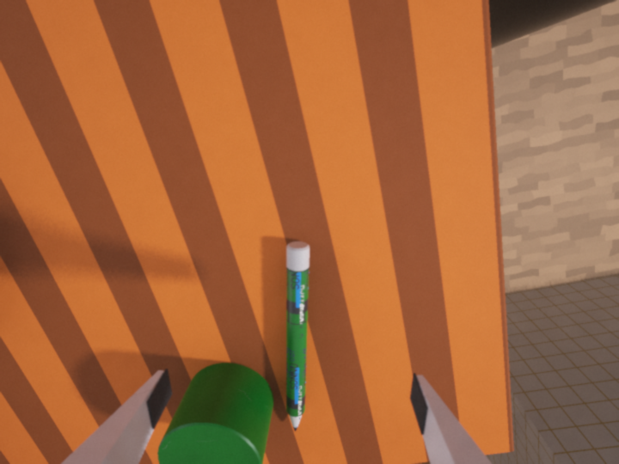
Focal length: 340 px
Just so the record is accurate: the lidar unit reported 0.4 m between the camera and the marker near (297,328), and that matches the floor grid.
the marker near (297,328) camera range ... 0.4 m
